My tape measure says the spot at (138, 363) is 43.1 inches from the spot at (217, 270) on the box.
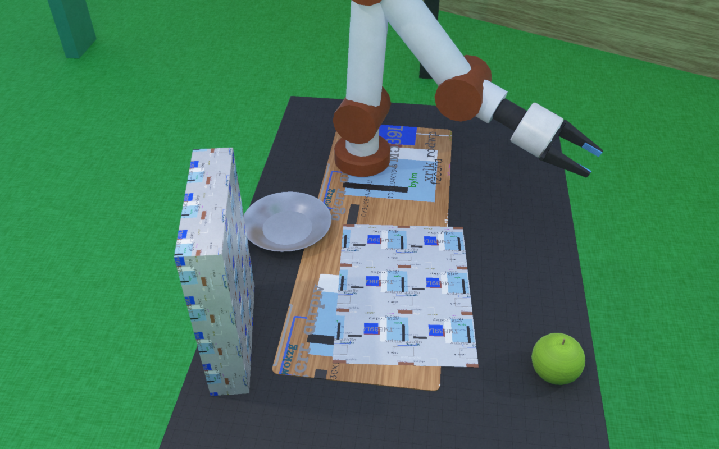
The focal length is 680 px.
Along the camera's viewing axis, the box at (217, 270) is 22.3 inches out.
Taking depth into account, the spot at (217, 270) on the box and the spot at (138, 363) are 43.1 inches apart.
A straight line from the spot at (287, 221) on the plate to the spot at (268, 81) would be 66.6 inches long.
